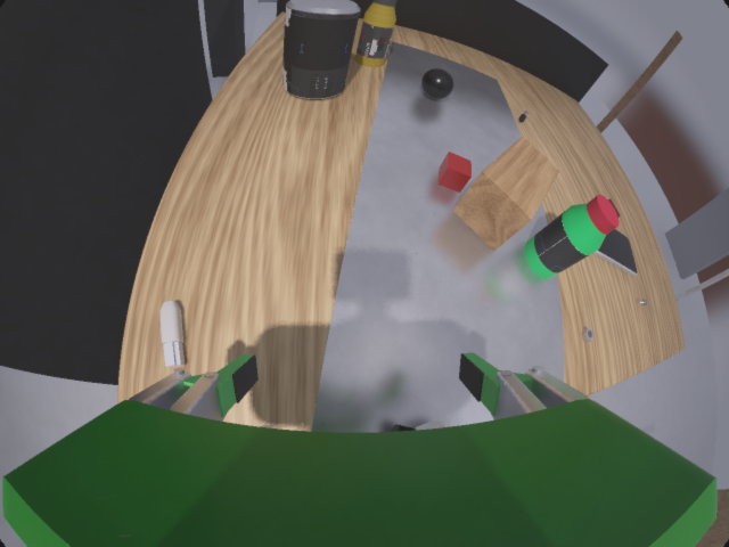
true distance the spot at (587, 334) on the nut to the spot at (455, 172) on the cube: 205 mm
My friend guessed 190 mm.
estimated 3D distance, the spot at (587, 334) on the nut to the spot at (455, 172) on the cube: 205 mm
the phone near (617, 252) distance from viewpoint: 276 mm
